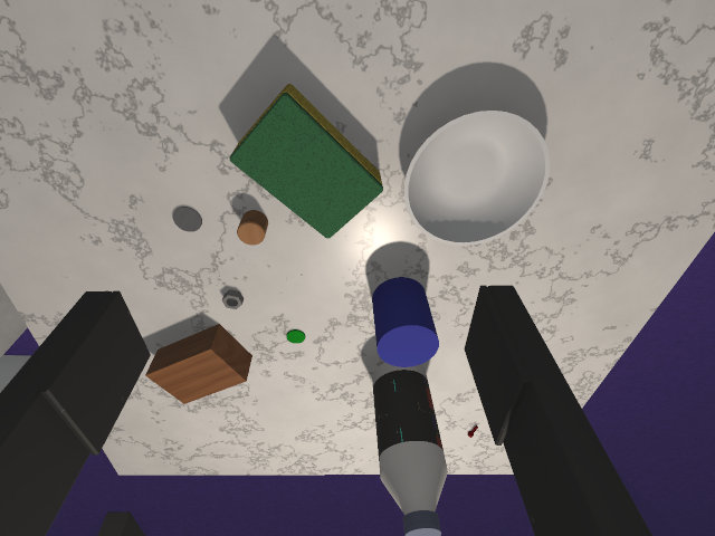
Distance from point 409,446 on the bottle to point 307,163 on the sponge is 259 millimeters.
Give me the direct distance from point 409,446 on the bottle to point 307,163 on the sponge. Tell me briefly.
You said it's 259 millimeters.
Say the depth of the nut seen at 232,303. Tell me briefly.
Depth: 358 millimeters.
